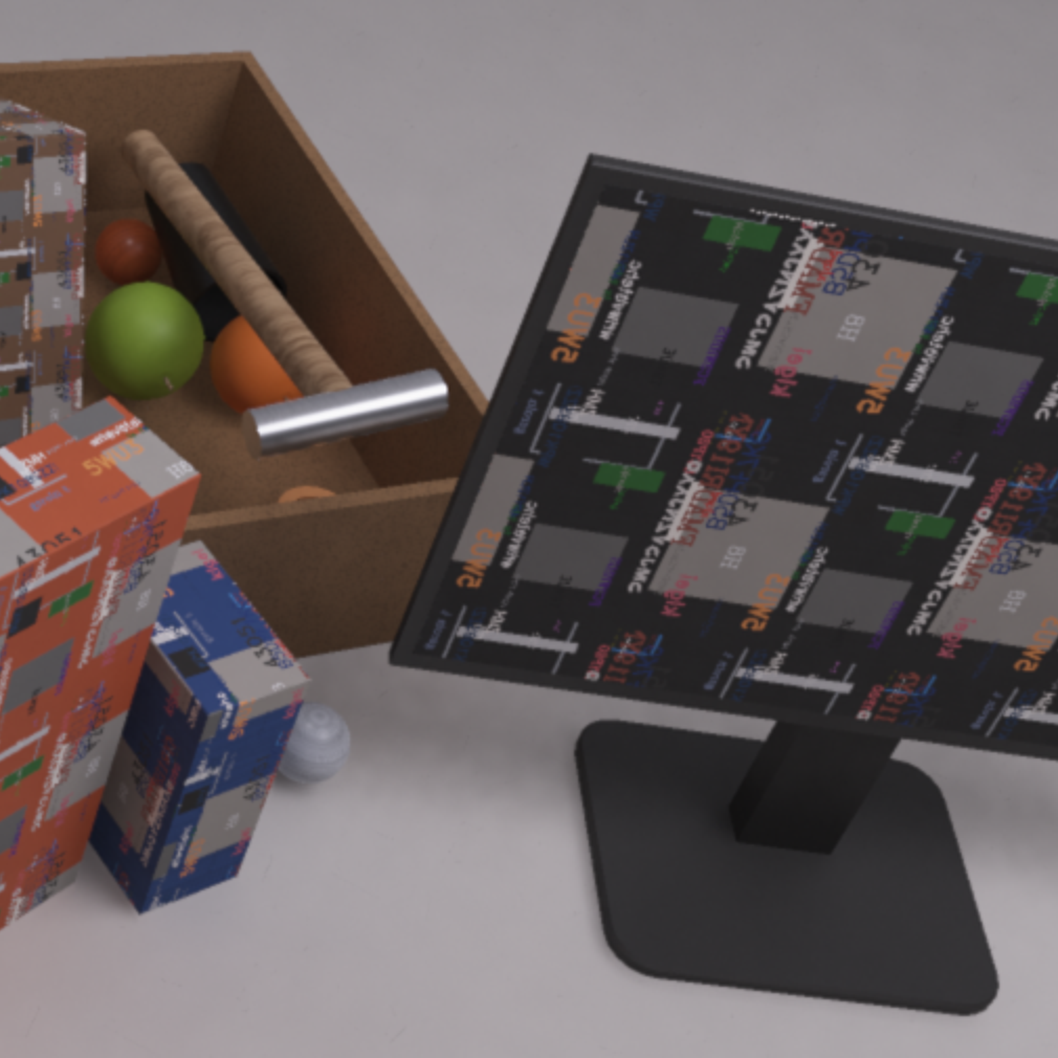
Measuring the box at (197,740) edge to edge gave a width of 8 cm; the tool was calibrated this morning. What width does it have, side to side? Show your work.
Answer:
True span = 8.0 cm (from the question)
So the width is 8.0 cm.
